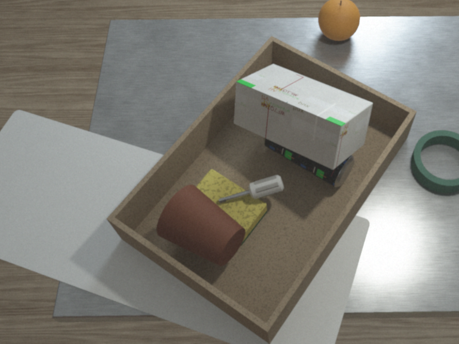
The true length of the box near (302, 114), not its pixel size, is 19.3 centimeters.
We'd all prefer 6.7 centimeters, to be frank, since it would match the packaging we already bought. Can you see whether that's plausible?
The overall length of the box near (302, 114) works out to 19.3 centimeters.
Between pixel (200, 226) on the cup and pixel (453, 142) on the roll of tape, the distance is 41.6 centimeters.
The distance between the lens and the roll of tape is 85.6 centimeters.
